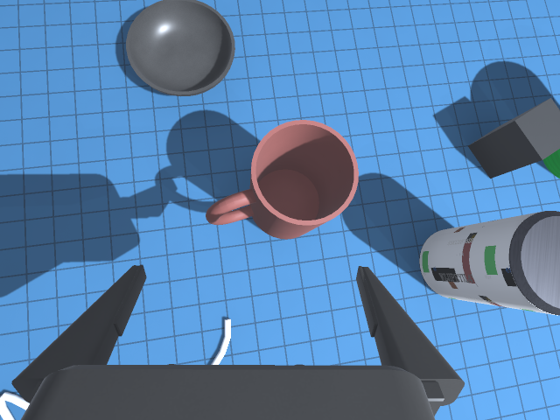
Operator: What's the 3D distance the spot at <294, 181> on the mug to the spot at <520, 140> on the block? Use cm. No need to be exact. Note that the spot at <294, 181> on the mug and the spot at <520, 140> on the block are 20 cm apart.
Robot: In the real scene, the spot at <294, 181> on the mug and the spot at <520, 140> on the block are separated by 20 cm, point to point.
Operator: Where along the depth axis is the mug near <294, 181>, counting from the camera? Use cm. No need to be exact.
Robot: In camera coordinates, the mug near <294, 181> has a depth of 33 cm.
